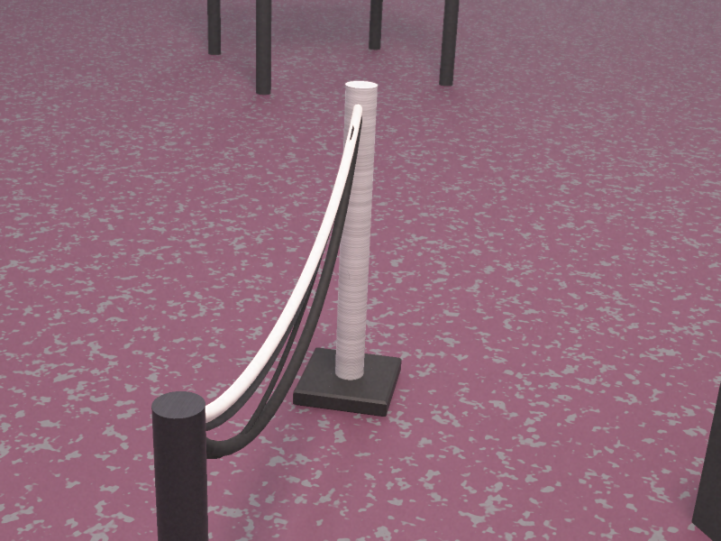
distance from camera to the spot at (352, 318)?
836 millimetres.
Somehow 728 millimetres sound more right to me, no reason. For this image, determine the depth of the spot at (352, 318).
836 millimetres.
